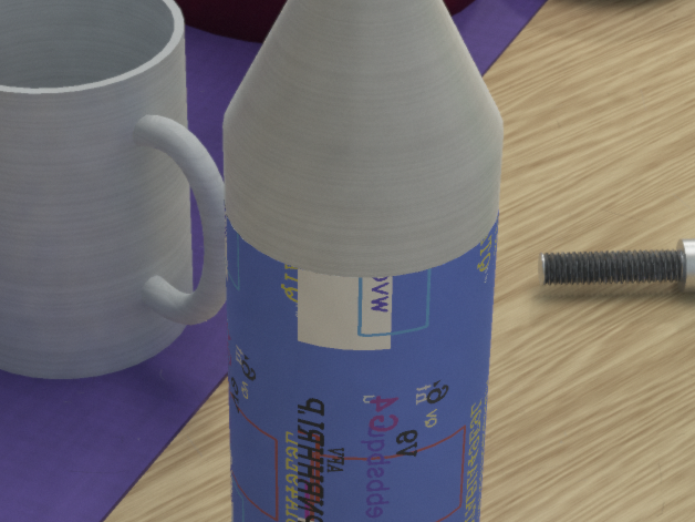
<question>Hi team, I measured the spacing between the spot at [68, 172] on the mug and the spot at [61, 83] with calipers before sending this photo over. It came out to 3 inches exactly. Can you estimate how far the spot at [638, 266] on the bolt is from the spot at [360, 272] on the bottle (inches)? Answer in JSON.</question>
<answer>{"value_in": 9}</answer>
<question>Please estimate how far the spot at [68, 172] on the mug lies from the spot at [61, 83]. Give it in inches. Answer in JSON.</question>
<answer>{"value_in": 3}</answer>
